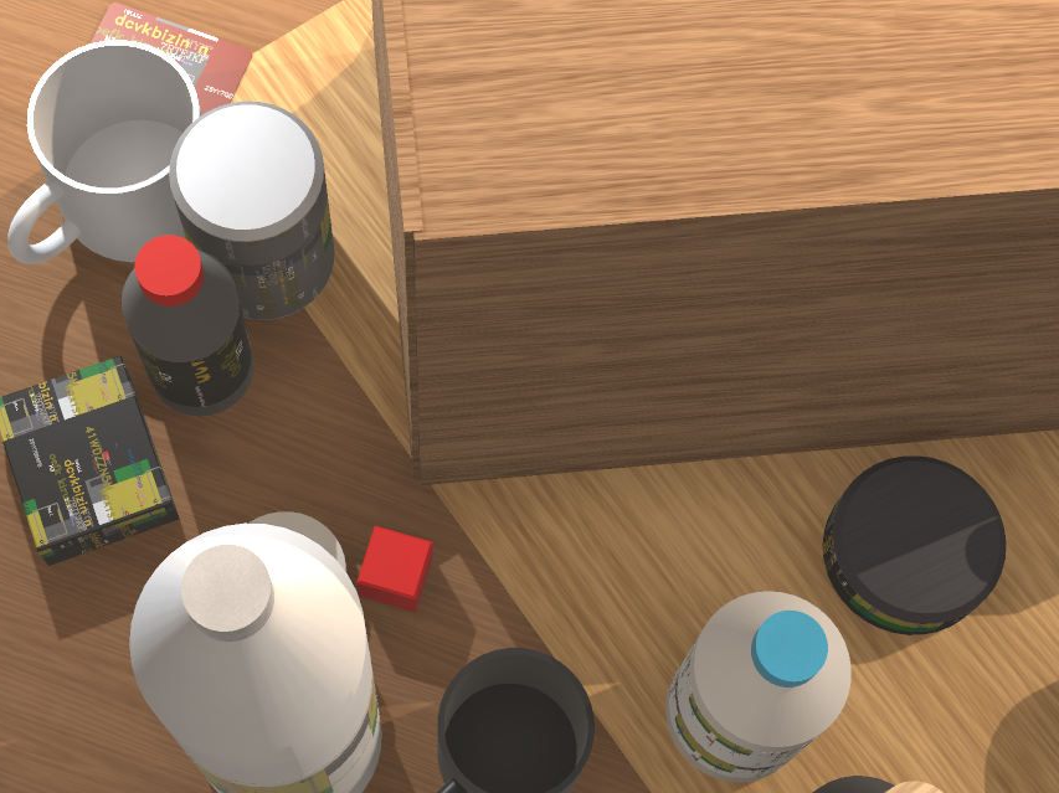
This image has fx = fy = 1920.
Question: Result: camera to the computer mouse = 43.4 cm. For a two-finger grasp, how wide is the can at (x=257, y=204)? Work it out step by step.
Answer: Depth ~ 91.6 cm
Opposite edges: (180, 220), (328, 201)
Apparent size = sqrt((328 - 180)**2 + (220 - 201)**2) = 149 px
Real size = depth * apparent size / focal length = 91.6 * 149 / 1920 = 7.1 cm
